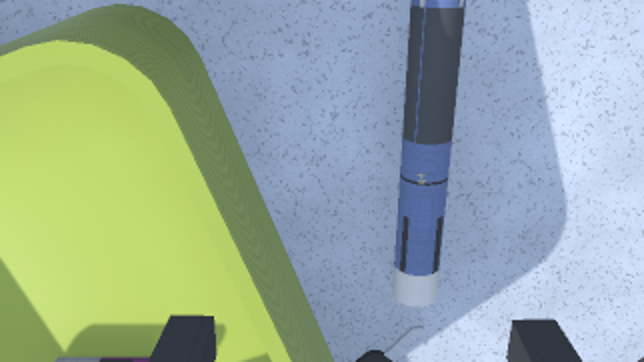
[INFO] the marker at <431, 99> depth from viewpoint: 8.5 inches
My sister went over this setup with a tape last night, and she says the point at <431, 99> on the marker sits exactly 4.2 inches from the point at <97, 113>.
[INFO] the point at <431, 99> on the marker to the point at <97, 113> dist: 4.2 inches
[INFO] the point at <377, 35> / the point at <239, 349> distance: 5.1 inches
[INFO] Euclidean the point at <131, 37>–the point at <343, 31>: 2.7 inches
